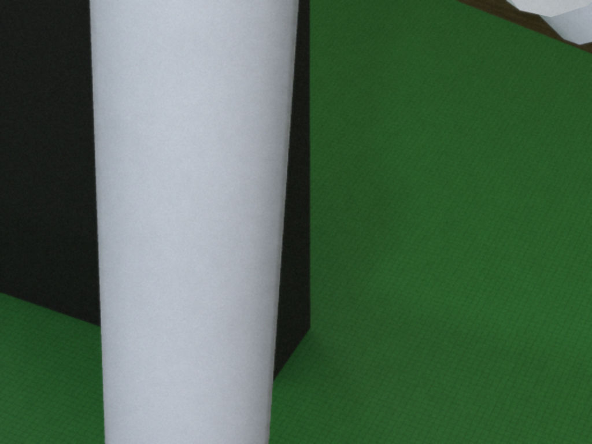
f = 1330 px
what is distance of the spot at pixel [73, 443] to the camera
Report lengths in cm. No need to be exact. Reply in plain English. 219 cm from the camera.
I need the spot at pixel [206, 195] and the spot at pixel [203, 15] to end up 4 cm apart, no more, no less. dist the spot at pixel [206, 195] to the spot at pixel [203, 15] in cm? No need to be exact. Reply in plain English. Straight line: 6 cm.
